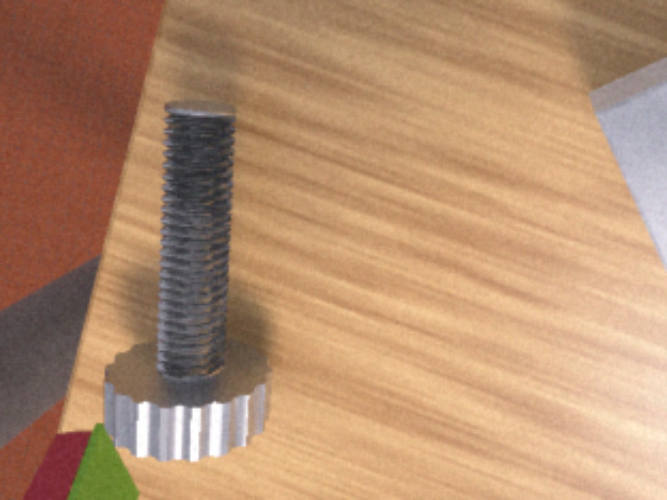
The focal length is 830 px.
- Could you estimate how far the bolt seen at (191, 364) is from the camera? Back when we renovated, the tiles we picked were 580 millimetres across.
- The camera is separated from the bolt seen at (191, 364) by 201 millimetres.
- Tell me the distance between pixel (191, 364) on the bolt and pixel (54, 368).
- A straight line from pixel (191, 364) on the bolt to pixel (54, 368) would be 548 millimetres long.
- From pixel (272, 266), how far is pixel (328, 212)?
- The straight-line distance between pixel (272, 266) and pixel (328, 212) is 21 millimetres.
